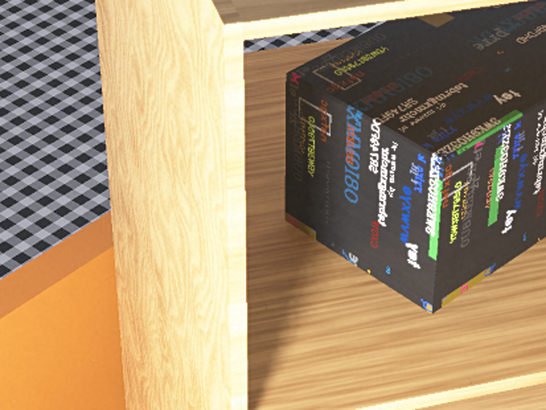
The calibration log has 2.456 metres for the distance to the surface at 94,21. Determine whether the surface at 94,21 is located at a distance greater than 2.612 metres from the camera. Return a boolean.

false

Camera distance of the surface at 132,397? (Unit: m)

The camera is 0.711 metres from the surface at 132,397.

